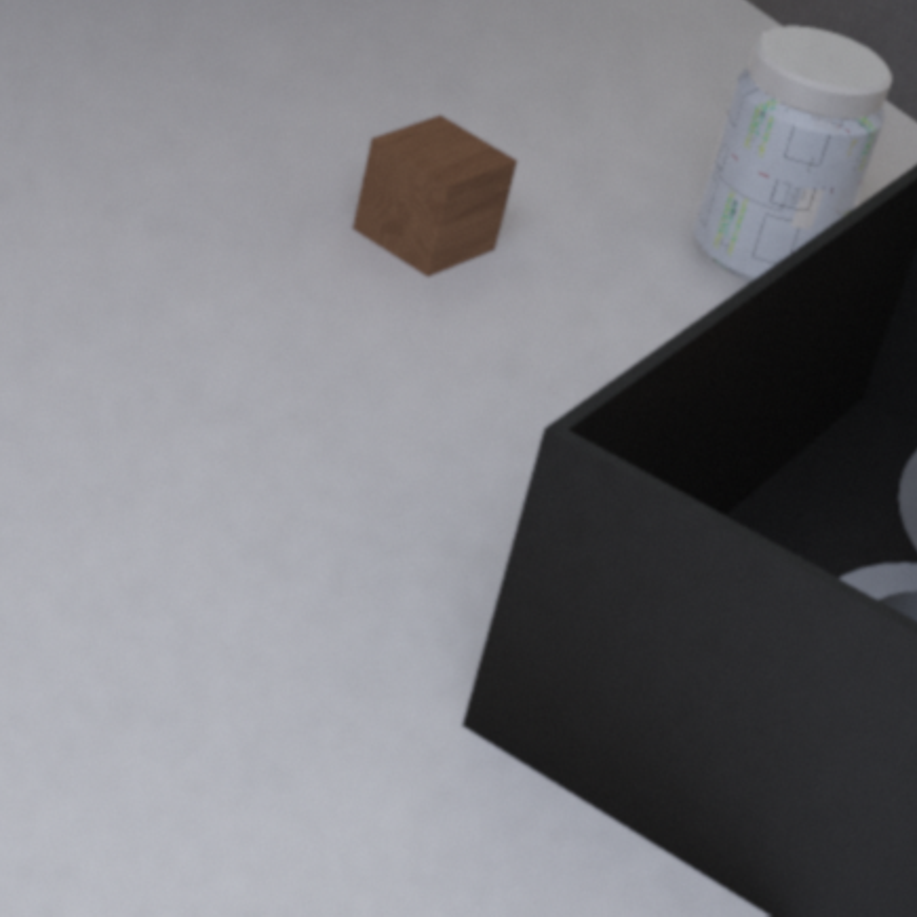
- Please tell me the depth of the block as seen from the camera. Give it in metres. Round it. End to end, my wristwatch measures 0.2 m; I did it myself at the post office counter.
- Approx. 1.02 m.
